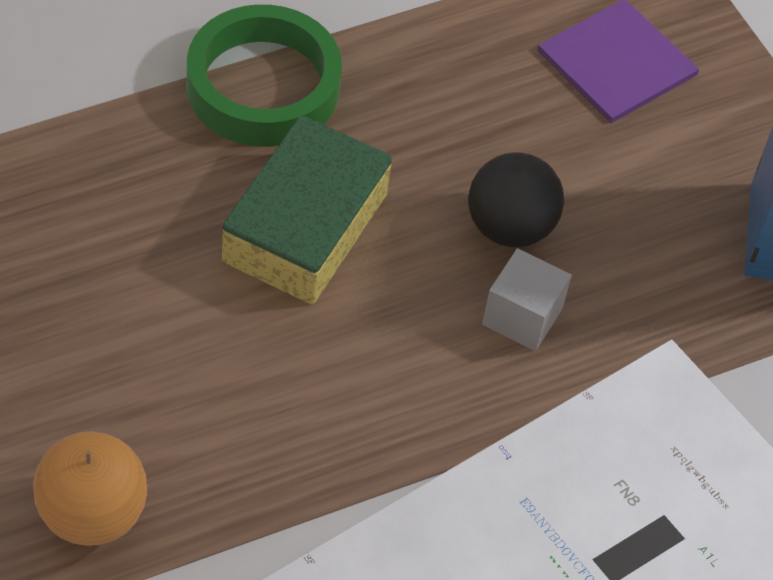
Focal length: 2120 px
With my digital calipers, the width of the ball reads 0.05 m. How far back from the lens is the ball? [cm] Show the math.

Actual size ≈ 5.0 cm, as given
Edge pixels: (468, 199), (563, 199)
Size in the image = 563 − 468 = 95 px
Distance from the camera = focal length × actual size / size in the image = 2120 × 5.0 / 95 = 111.6 cm
